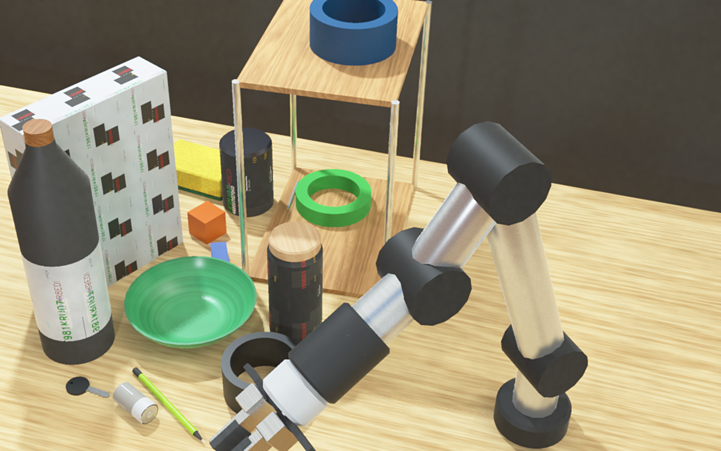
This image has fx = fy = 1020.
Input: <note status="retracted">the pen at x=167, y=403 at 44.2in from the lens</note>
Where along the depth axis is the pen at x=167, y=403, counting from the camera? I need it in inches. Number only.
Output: 46.2
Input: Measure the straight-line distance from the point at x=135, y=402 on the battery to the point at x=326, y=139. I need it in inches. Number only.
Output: 29.8
